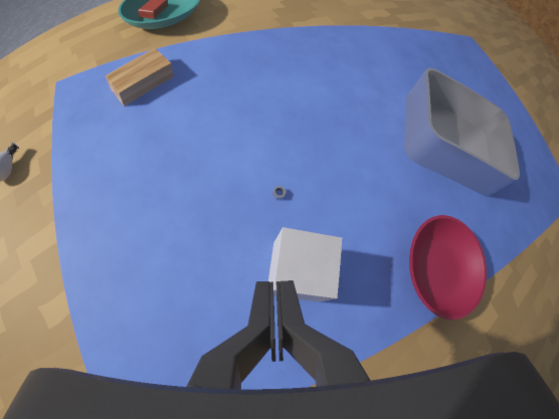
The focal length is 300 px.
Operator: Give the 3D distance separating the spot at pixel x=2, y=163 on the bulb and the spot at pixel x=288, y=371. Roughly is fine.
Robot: Roughly 31 cm
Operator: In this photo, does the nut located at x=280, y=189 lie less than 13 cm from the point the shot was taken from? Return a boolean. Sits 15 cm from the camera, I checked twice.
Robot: False
